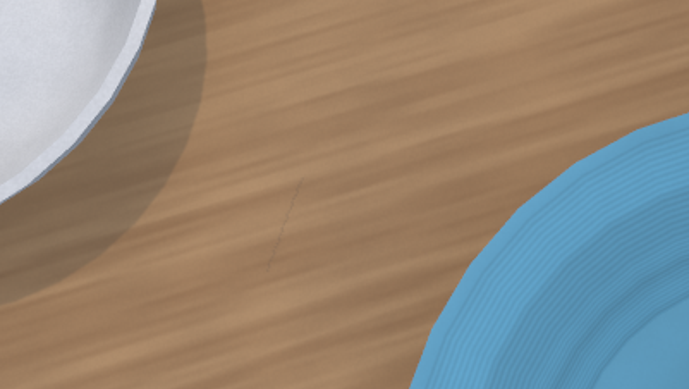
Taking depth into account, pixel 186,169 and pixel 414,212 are 6.2 cm apart.
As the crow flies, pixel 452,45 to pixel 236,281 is 8.6 cm.
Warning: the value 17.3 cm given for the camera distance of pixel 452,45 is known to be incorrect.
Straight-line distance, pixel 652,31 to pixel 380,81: 7.6 cm.
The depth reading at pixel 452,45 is 16.9 cm.
